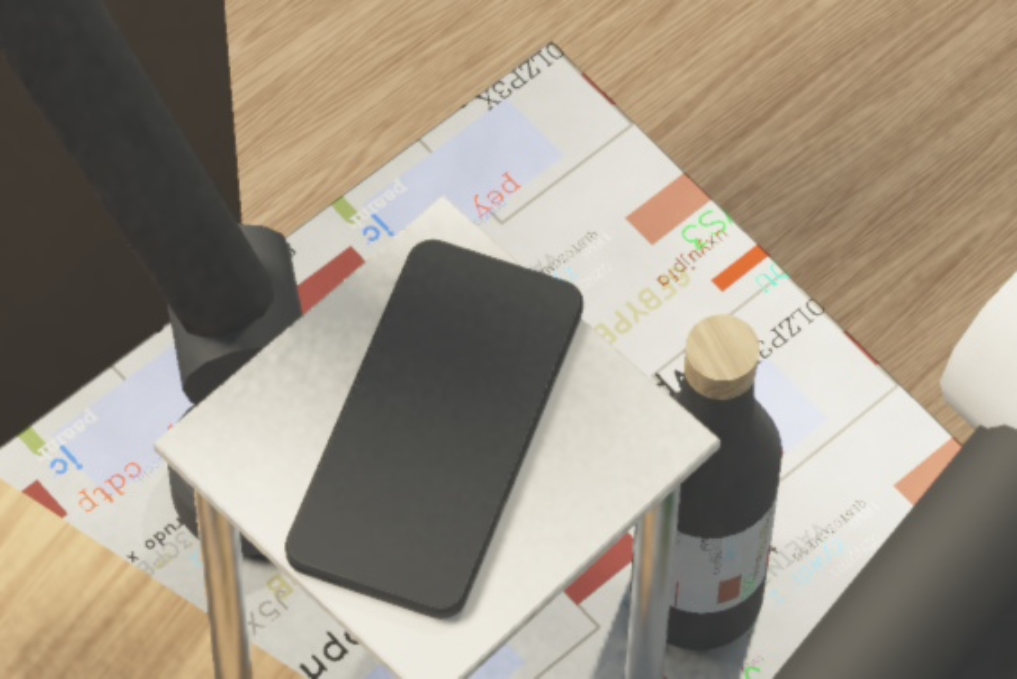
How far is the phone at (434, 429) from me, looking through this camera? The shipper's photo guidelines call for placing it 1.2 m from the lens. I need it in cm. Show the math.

Real span ~ 7.2 cm
Edges: (348, 392), (520, 462)
Span in the image = sqrt((520 - 348)**2 + (462 - 392)**2) = 186 px
Focal length ~ 4620 px
Distance from the camera = focal length * real span / span in the image = 4620 * 7.2 / 186 = 178.8 cm
